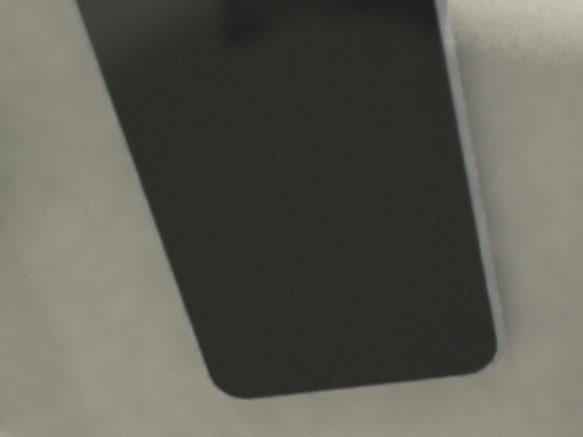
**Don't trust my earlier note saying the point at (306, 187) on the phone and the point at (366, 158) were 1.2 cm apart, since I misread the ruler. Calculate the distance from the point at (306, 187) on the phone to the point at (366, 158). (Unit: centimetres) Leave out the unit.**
1.5

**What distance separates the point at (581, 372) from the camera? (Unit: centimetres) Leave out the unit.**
18.7

